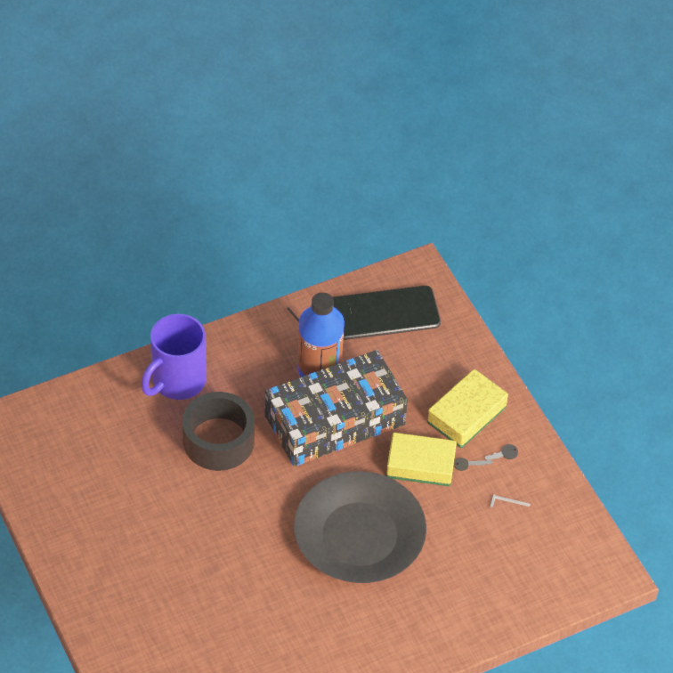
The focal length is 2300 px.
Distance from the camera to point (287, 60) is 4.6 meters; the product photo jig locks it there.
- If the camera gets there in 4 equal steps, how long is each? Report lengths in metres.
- 1.15 meters
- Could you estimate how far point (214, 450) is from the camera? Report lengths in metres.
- 3.08 meters
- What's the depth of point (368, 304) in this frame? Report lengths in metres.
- 3.29 meters
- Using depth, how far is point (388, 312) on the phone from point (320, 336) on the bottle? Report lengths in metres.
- 0.19 meters
